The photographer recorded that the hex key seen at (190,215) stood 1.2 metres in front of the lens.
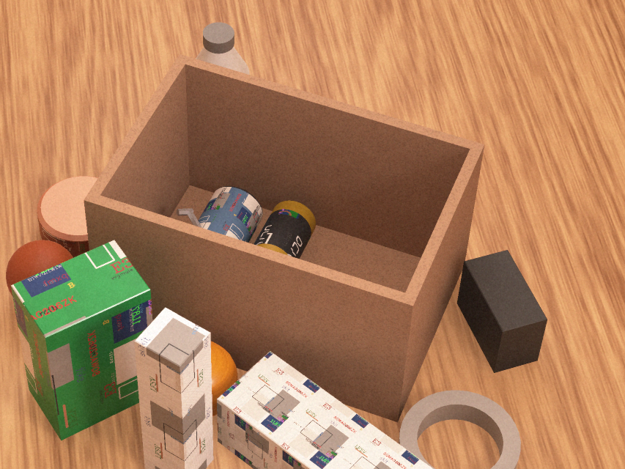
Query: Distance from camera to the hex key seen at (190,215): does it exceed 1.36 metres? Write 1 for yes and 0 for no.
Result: 0
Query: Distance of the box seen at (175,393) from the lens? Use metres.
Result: 1.01 metres.
